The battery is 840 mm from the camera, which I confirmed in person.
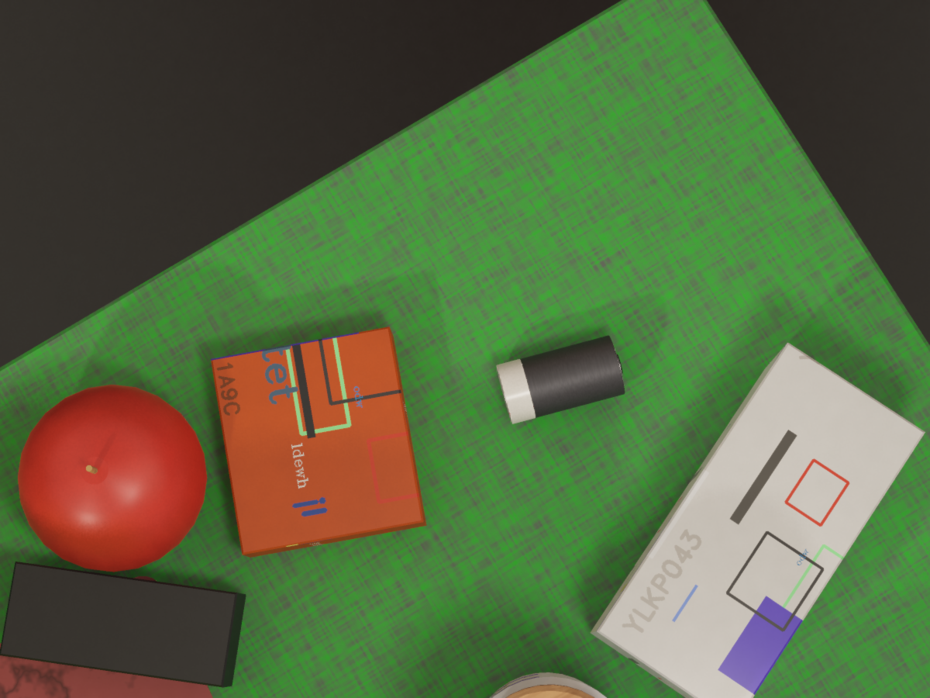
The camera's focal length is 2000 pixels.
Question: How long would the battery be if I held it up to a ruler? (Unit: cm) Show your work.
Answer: Depth = 84.0 cm (from the question)
Edge pixels: (503, 395), (620, 363)
Apparent span = √((620 − 503)² + (395 − 363)²) = 121 px
Real span = depth × apparent span / focal length = 84.0 × 121 / 2000 = 5.1 cm
